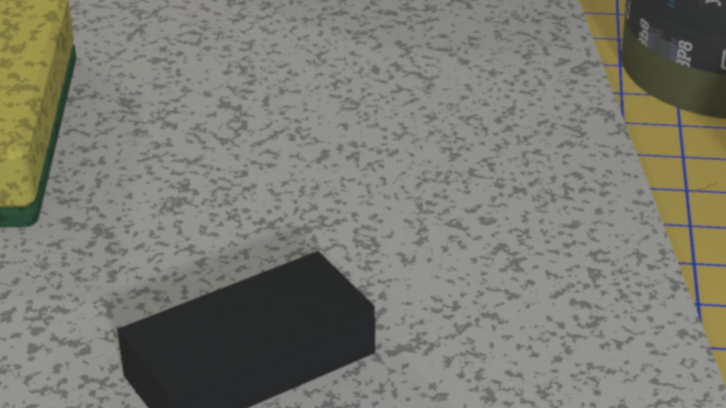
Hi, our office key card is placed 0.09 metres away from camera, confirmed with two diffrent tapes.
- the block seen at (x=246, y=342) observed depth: 0.354 metres.
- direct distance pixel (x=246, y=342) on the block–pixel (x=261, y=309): 0.012 metres.
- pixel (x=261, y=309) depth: 0.364 metres.
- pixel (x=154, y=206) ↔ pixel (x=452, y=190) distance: 0.081 metres.
